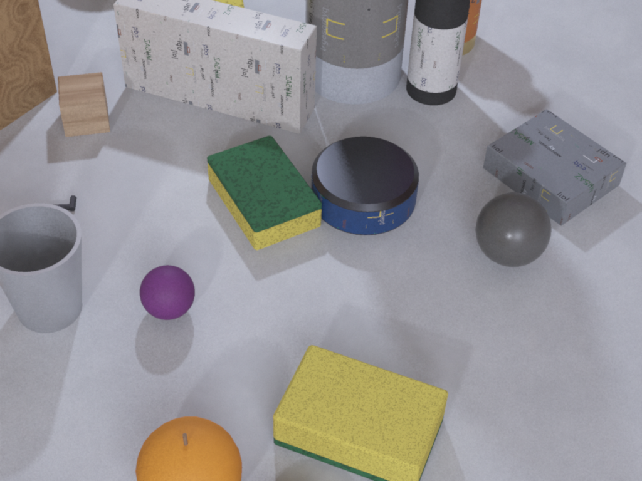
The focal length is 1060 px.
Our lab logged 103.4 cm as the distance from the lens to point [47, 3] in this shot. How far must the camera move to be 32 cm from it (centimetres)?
That comes to 71.4 cm.
